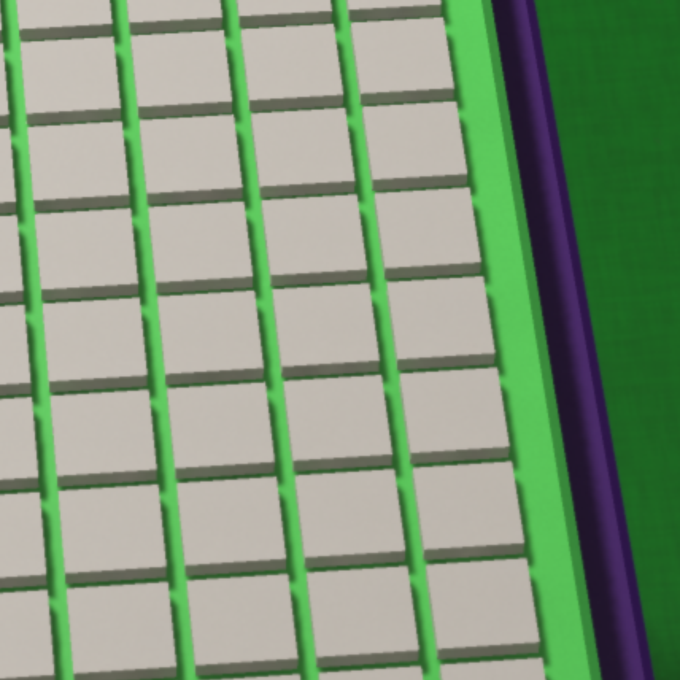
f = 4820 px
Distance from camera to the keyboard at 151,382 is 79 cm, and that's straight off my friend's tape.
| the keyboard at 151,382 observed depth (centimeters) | 79 |
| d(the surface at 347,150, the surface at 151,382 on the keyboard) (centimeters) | 5.8 |
